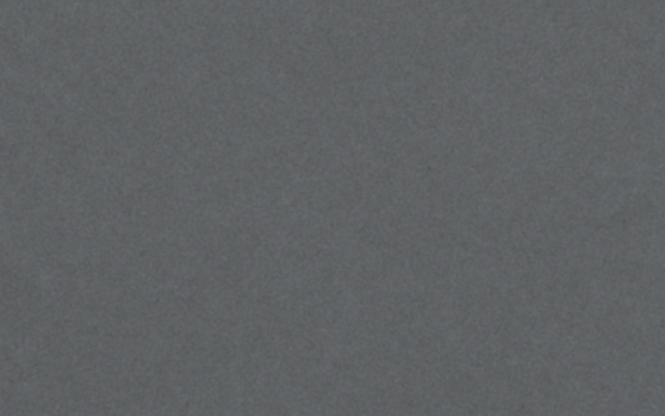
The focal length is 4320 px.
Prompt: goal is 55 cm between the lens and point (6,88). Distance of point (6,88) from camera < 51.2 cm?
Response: Yes.

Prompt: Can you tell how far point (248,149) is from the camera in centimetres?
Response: 41.2

